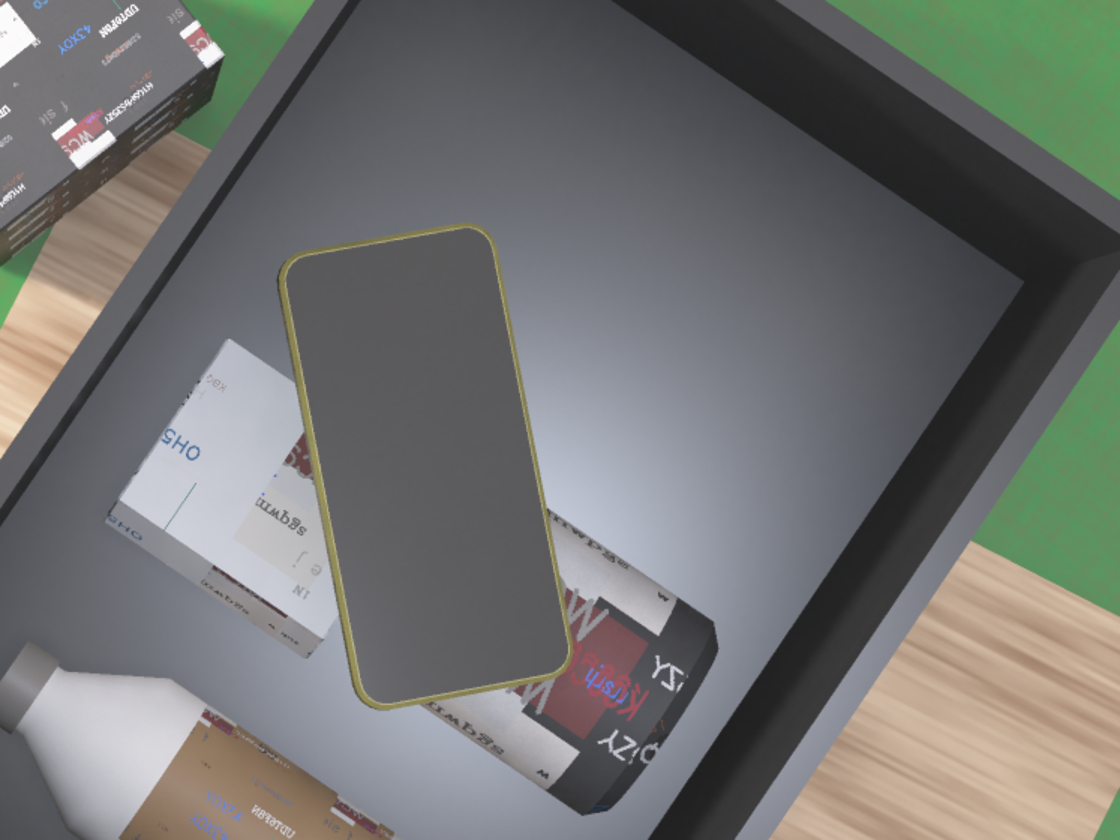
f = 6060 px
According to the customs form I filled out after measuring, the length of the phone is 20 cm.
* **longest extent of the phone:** 20 cm.
